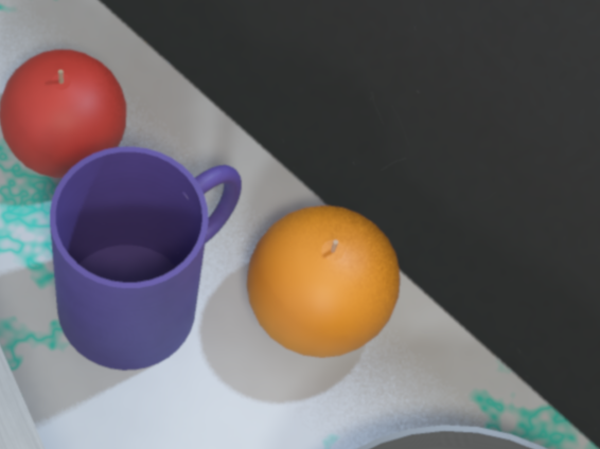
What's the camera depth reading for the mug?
Somewhere near 32.8 inches.
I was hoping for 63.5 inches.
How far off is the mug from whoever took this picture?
32.8 inches, roughly.
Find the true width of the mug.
Approximately 3.2 inches.
